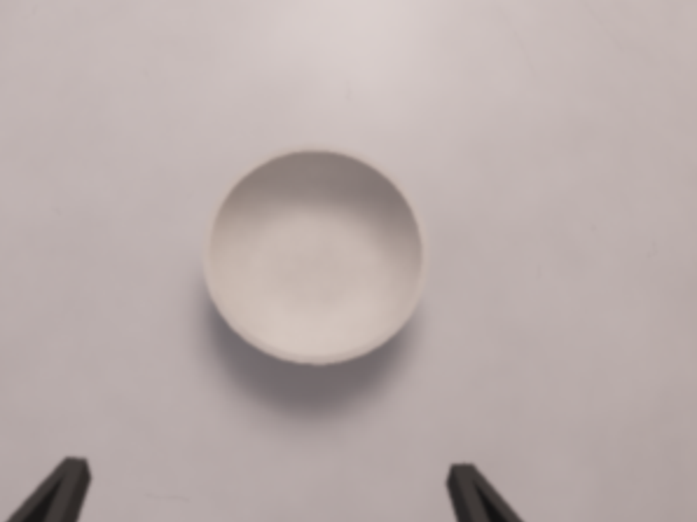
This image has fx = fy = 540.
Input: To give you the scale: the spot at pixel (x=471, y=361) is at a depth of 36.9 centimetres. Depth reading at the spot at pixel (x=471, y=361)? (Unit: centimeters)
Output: 36.9 centimetres
